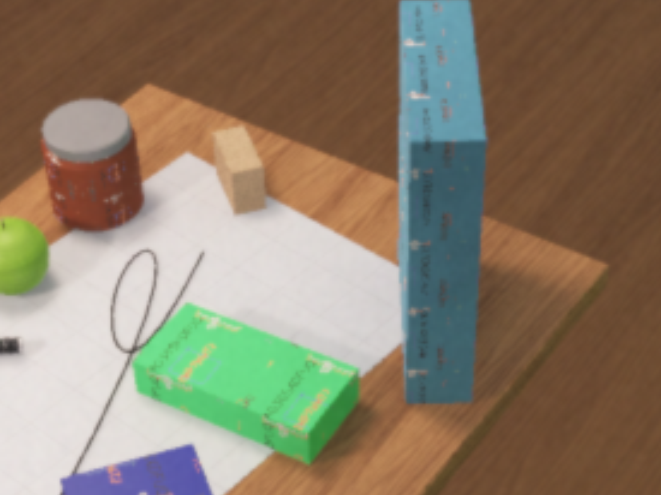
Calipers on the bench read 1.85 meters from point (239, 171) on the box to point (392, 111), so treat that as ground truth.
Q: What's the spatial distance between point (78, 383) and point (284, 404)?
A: 0.23 meters
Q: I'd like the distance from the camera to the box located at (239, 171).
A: 1.83 meters
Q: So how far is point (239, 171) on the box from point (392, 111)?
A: 1.85 meters
